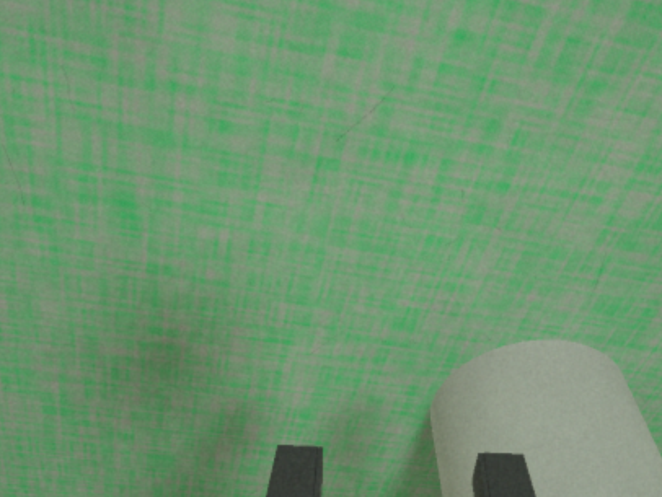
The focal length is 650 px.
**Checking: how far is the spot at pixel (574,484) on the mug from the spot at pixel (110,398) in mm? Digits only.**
172

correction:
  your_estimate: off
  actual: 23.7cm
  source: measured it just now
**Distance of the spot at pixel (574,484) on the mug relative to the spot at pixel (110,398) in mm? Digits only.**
237

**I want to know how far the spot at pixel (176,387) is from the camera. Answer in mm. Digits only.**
345

